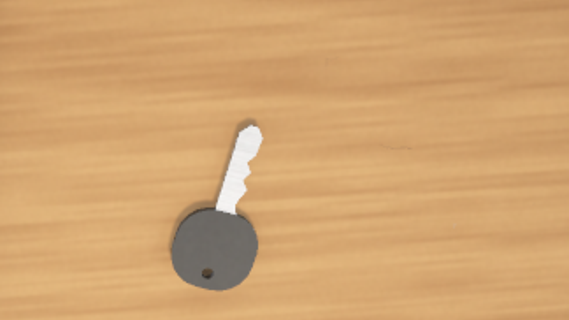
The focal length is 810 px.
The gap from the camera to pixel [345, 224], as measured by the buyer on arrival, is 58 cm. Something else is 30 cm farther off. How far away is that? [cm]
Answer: It works out to 88 cm.
